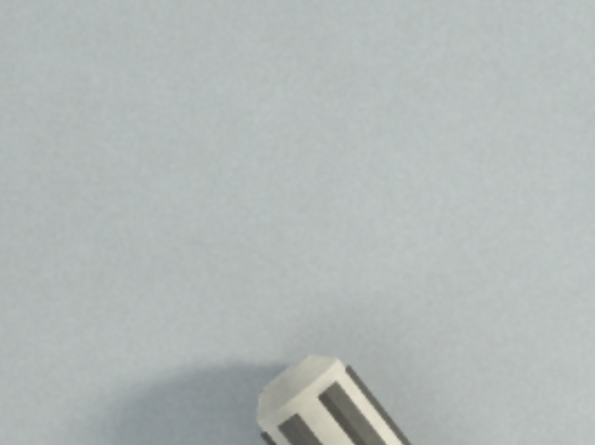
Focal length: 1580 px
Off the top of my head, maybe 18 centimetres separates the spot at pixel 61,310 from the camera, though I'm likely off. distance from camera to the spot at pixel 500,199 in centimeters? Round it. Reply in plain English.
24 centimetres from the camera.

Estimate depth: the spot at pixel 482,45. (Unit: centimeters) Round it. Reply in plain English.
Looks like 24 centimetres.

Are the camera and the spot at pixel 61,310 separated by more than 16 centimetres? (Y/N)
Y.

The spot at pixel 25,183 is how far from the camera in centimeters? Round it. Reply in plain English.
It's roughly 25 centimetres from the lens.

